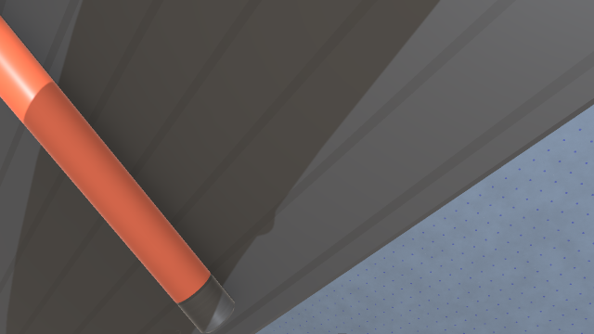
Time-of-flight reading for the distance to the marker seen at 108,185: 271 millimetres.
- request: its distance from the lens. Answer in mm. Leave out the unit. 271
